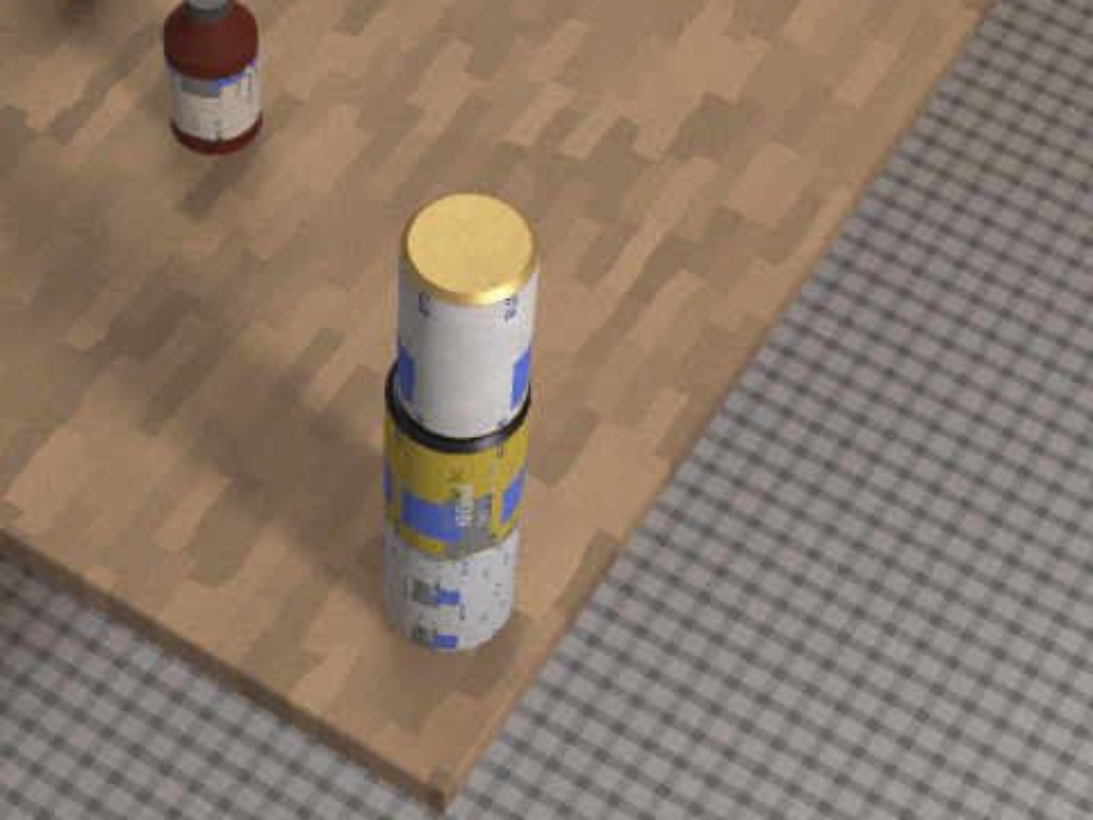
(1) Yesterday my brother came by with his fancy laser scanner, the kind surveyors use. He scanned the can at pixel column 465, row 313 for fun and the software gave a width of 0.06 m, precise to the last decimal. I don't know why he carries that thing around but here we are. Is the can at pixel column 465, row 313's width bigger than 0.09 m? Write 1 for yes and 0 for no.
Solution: 0
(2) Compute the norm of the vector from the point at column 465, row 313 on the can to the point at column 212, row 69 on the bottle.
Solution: I get 0.43 m.
